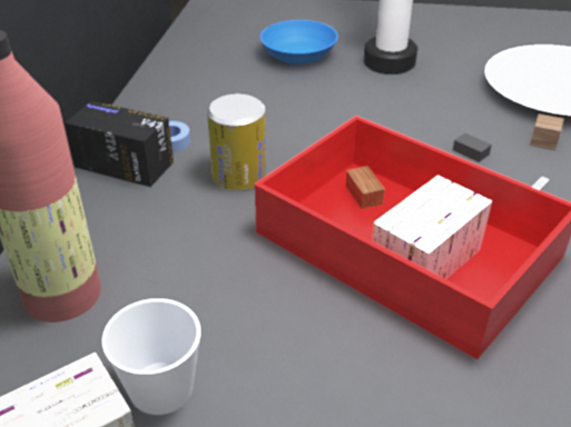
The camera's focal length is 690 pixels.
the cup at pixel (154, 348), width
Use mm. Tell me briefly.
Just about 83 mm.
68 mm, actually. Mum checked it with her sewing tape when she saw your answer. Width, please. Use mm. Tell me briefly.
Based on your figure, 68 mm.
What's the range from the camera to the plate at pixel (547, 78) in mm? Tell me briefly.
The depth is 911 mm.
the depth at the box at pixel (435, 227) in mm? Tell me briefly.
The depth is 597 mm.
